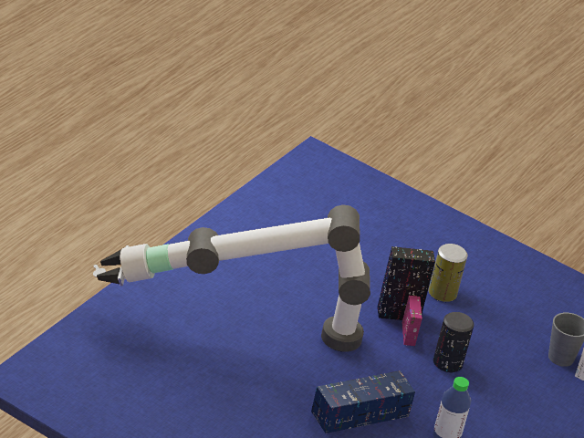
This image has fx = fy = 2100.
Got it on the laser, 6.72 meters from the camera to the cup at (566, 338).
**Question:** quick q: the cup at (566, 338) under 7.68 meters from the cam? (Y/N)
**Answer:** Y

